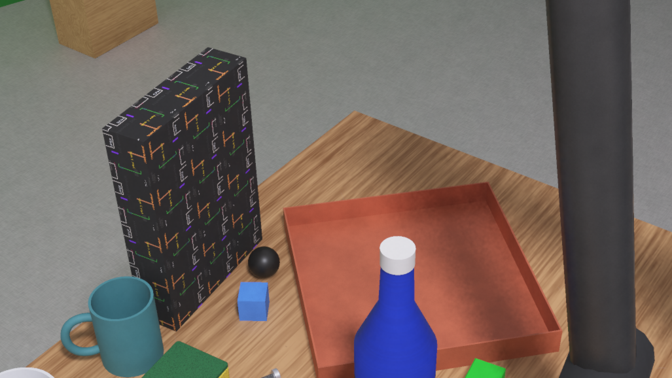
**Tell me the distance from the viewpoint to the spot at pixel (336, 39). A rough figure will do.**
138 inches

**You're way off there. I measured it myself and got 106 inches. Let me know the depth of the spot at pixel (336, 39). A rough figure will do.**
106 inches

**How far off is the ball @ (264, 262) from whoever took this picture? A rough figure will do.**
37 inches

